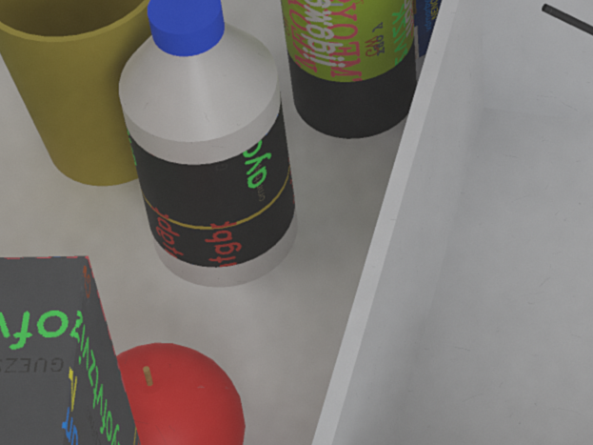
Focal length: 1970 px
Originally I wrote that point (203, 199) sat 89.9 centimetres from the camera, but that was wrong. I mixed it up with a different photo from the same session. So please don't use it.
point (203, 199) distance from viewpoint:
83.6 centimetres
